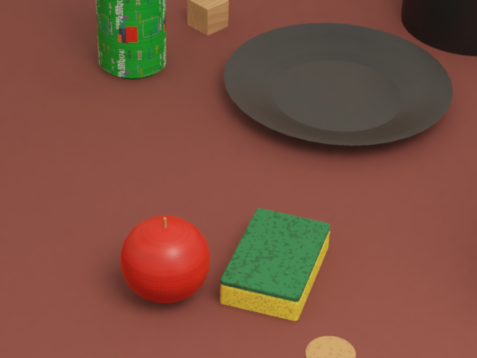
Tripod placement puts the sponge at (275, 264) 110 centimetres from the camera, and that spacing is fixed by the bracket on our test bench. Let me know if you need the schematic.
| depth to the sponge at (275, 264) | 110 centimetres |
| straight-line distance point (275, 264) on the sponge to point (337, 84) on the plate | 37 centimetres |
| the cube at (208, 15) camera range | 145 centimetres |
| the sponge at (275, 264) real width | 8 centimetres |
